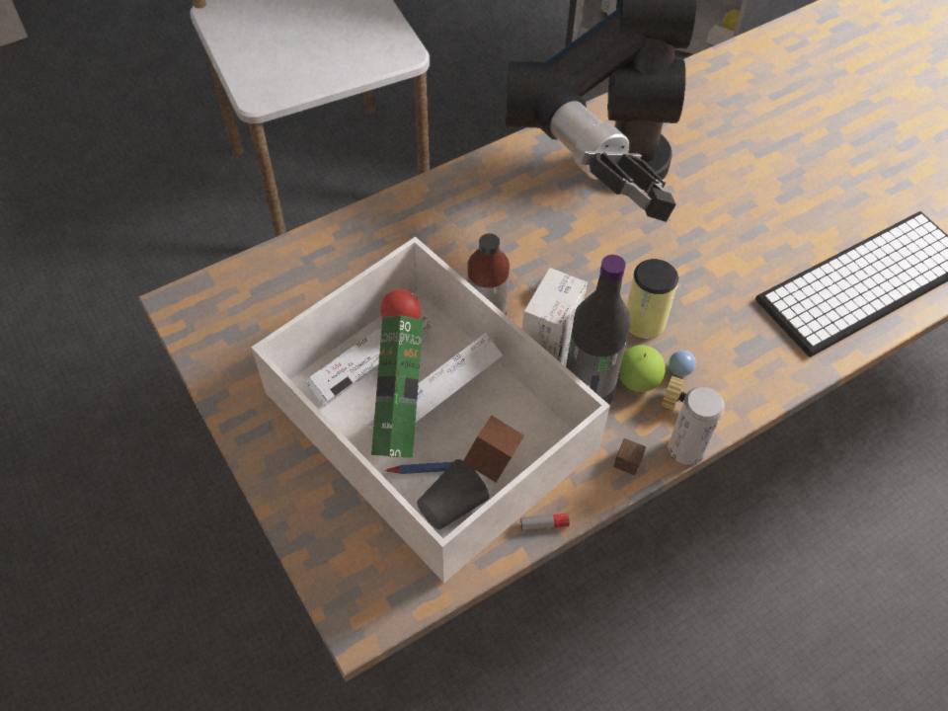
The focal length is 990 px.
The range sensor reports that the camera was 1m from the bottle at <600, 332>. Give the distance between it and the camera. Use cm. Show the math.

Depth = 100.0 cm (as stated)
So the depth is 100.0 cm.
